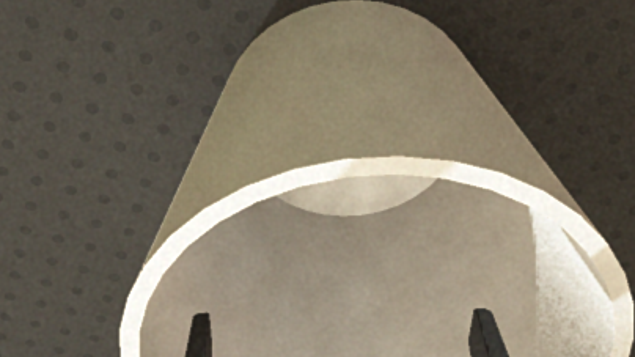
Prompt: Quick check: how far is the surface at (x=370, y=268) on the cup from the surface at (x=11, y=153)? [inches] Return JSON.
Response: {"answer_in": 3.5}

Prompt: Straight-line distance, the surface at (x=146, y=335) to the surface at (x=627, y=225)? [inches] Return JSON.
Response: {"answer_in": 5.3}

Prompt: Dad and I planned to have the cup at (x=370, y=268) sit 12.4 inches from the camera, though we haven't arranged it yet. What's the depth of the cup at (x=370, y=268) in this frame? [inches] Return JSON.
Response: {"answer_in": 8.1}

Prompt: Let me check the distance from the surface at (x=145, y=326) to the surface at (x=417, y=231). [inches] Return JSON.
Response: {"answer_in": 3.3}

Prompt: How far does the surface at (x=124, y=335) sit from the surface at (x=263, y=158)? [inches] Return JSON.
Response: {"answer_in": 1.5}

